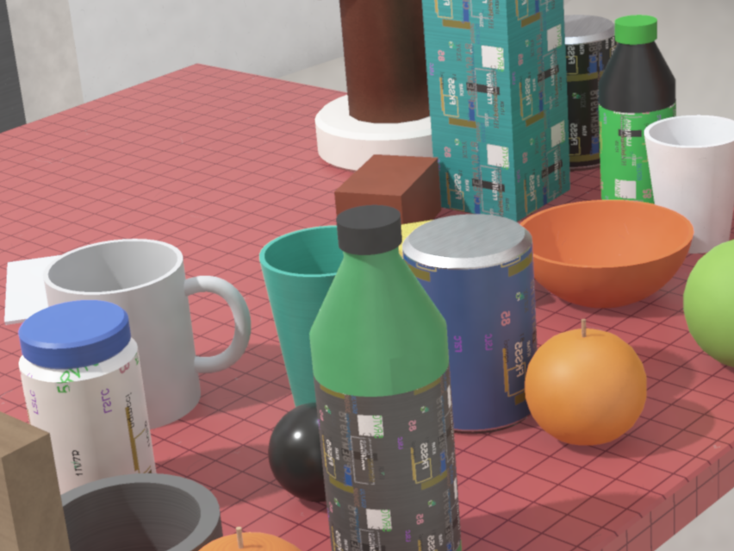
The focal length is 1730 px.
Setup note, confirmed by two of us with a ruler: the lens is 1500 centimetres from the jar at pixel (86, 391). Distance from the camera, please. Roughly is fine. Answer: Roughly 90 centimetres. The 1500 centimetres figure must have the wrong number or unit.
